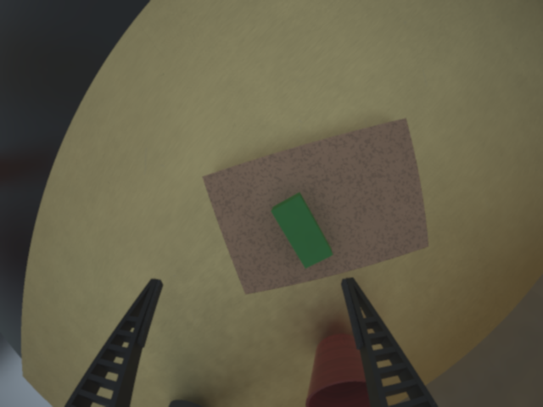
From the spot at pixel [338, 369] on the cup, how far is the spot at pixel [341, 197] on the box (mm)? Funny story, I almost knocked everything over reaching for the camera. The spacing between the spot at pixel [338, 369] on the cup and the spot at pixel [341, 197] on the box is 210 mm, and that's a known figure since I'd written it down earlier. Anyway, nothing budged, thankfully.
210 mm
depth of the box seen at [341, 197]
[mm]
262 mm
